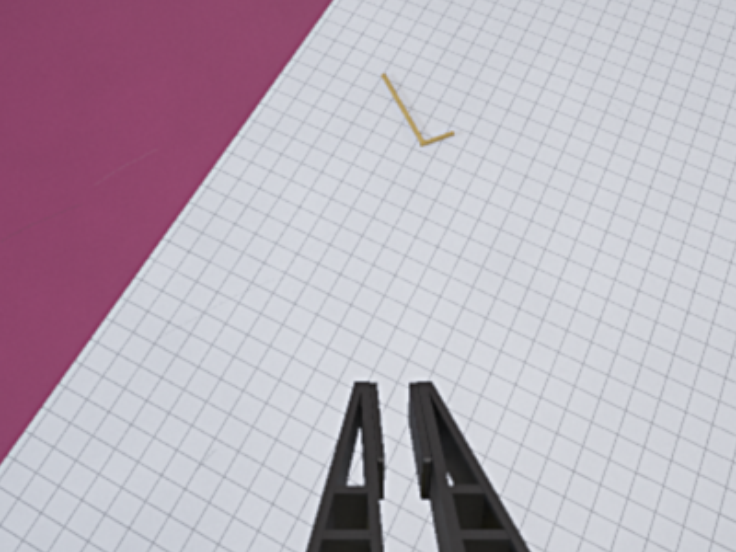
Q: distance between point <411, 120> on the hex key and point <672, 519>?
20.5 cm
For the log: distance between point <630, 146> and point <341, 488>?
30.3 cm
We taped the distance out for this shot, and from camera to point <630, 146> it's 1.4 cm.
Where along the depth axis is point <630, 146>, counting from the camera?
Roughly 35.3 cm. The 1.4 cm figure must have the wrong number or unit.
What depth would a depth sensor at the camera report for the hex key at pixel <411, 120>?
35 cm
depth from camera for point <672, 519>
28.1 cm
